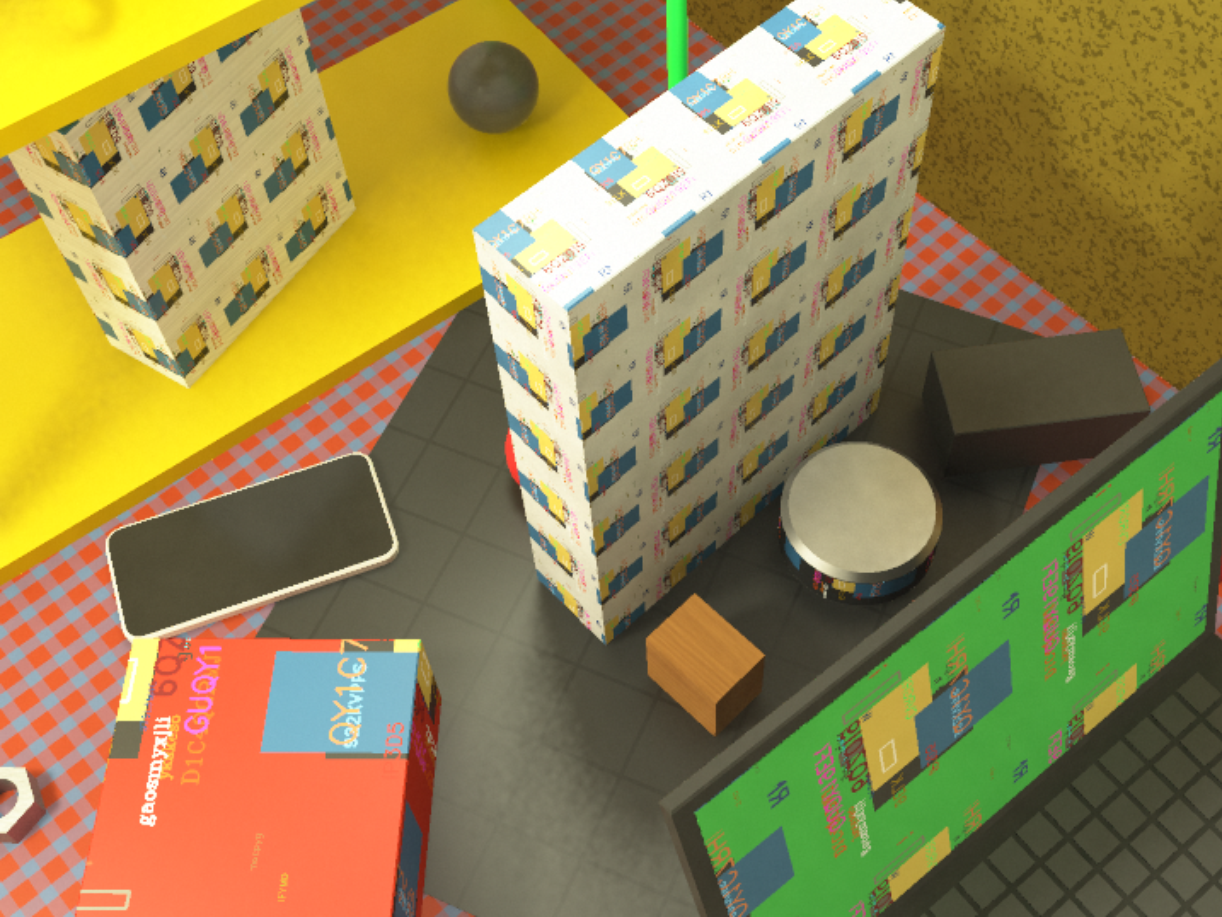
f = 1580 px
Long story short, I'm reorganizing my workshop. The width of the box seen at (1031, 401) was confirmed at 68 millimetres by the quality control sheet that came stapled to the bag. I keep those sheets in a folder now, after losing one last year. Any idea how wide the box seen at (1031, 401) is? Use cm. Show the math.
Physical size = 6.8 cm (from the question)
So the width is 6.8 cm.
